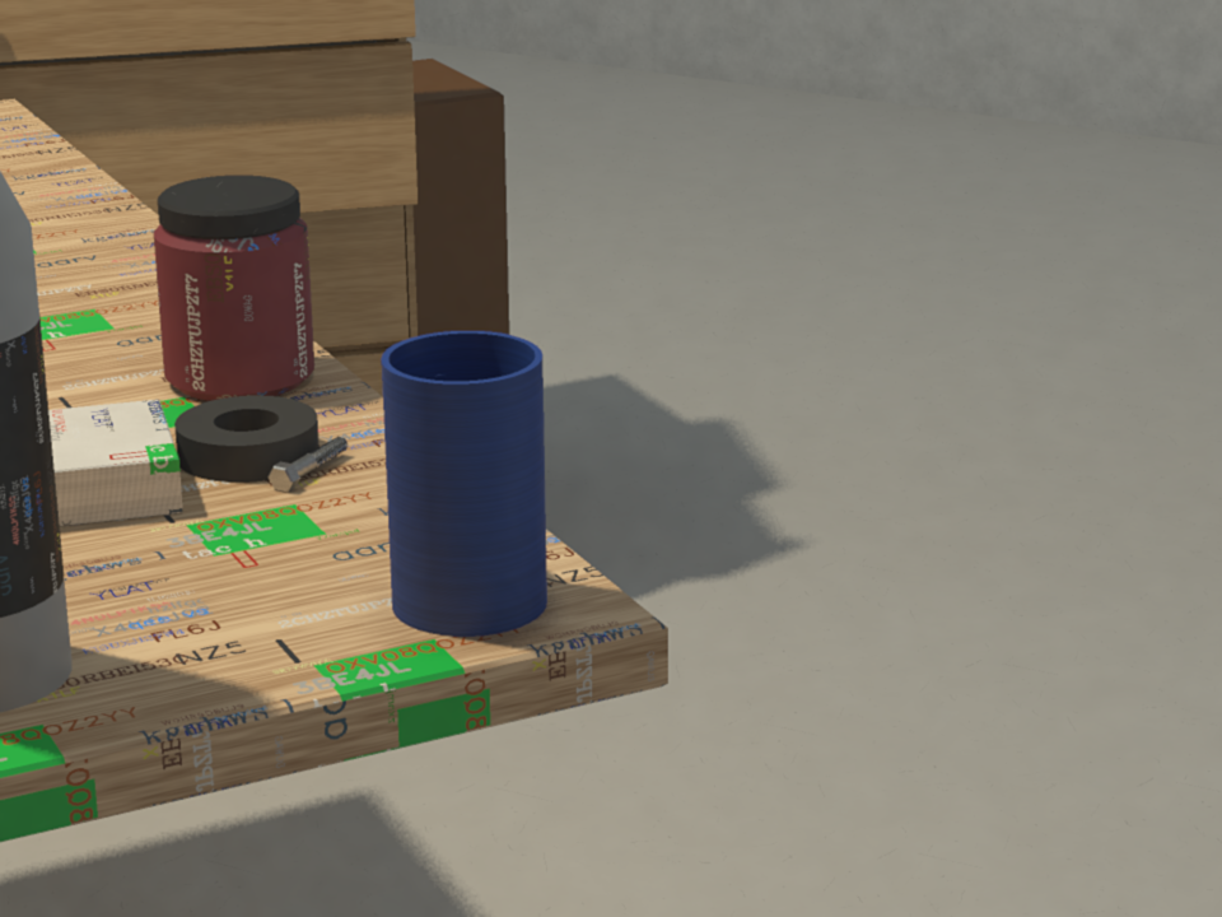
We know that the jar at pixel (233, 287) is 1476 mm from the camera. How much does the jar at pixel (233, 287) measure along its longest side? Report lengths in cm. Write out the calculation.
Depth ≈ 147.6 cm (from the question)
Edge pixels: (226, 176), (242, 395)
Apparent size = √((242 - 226)² + (395 - 176)²) = 220 px
Focal length ≈ 2600 px
Actual size = depth · apparent size / focal length = 147.6 · 220 / 2600 = 12.5 cm
